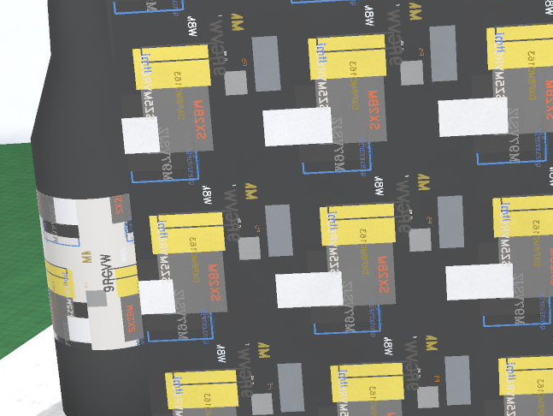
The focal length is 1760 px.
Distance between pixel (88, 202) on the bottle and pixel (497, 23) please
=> Approx. 10.1 inches.
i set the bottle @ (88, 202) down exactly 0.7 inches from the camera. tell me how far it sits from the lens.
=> It looks closer to 31.8 inches, so I'd double-check that 0.7 inches.
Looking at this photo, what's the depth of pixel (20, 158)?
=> Approx. 153.4 inches.
